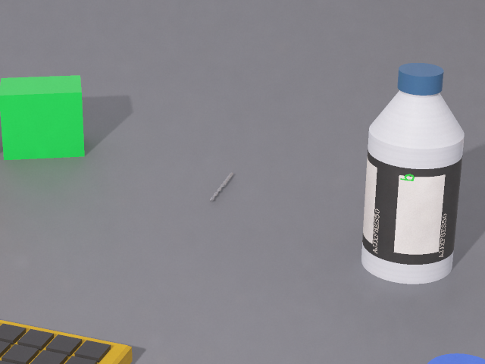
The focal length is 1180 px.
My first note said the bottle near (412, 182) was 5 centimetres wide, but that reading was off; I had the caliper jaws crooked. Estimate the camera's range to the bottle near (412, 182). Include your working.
Real size: about 6.3 cm
Edges: (367, 169), (459, 177)
Size in pixels = sqrt((459 - 367)^2 + (177 - 169)^2) = 92 px
Distance from the camera = focal length * real size / size in pixels = 1180 * 6.3 / 92 = 80.8 cm
